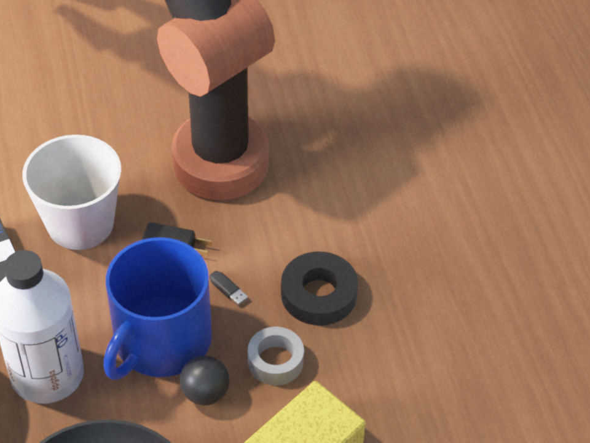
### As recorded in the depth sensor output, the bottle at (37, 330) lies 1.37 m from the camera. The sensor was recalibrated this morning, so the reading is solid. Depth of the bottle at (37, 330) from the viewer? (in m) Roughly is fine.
1.37

